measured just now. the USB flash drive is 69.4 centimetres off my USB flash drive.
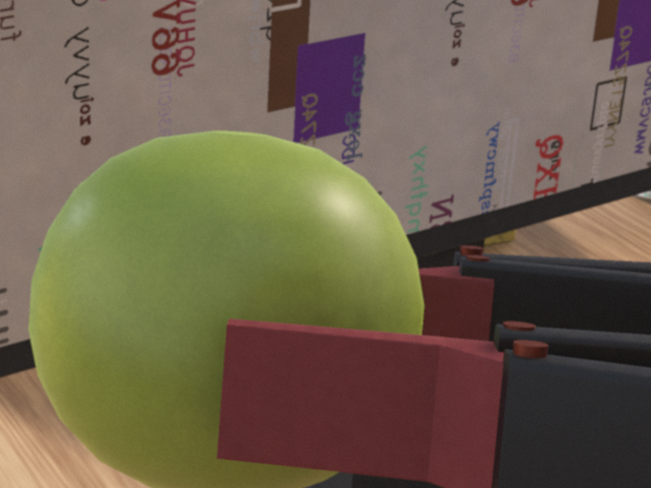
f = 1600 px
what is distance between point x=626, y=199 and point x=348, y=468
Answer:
77.6 centimetres.
